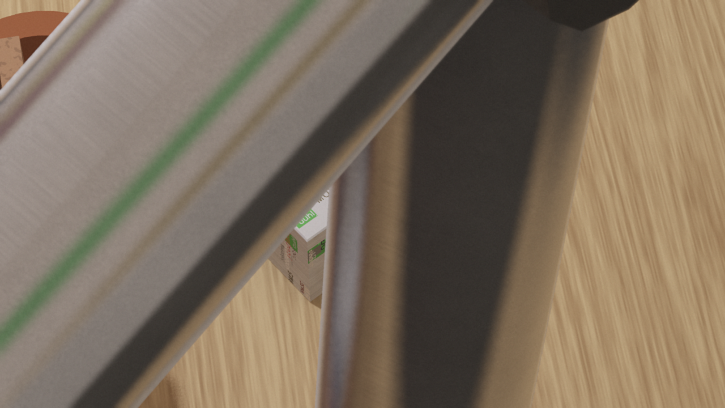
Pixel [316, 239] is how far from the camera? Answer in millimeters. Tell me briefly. Looks like 1256 millimeters.
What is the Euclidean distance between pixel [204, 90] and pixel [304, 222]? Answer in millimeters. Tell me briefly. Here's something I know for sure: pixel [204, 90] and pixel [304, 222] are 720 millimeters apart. Using the given value, 720 millimeters.
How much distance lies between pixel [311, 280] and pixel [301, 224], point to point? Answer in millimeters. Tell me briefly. 42 millimeters
